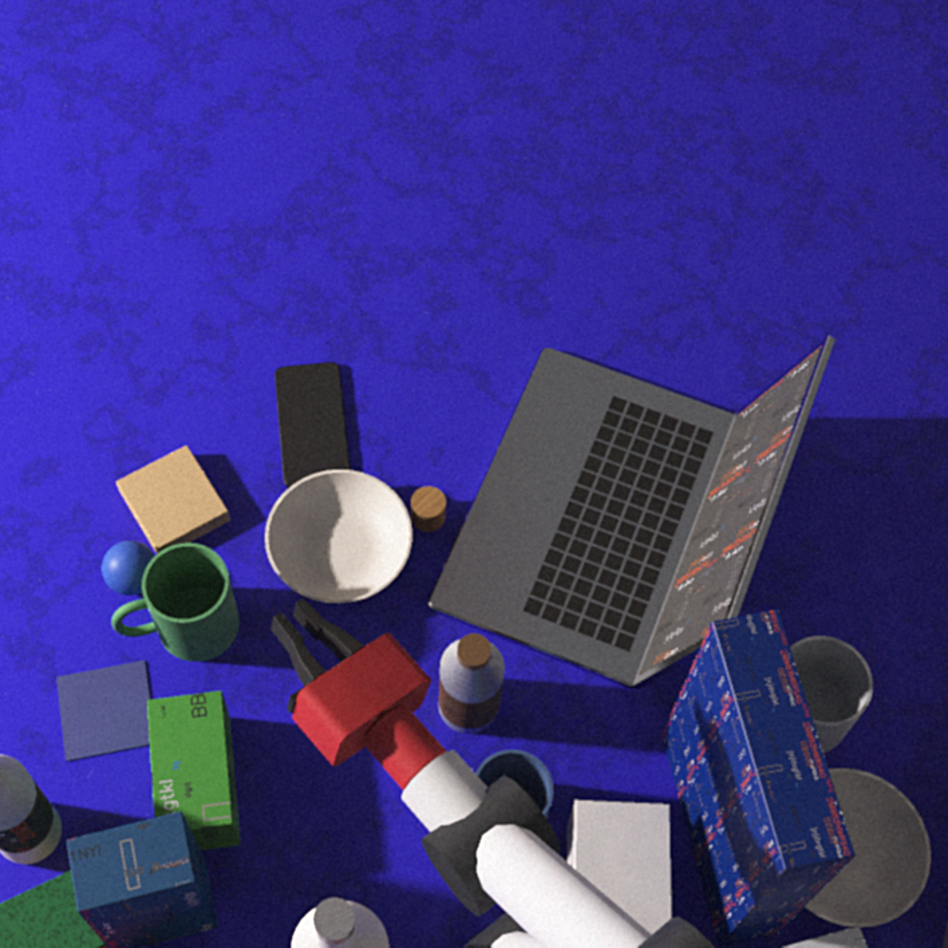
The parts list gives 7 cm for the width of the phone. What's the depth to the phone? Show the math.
True size = 7.0 cm, as given
Edges: (279, 427), (344, 421)
Size in the image = √((344 − 279)² + (427 − 421)²) = 65 px
Focal length ≈ 1620 px
Distance = focal length × true size / size in the image = 1620 × 7.0 / 65 = 174.5 cm
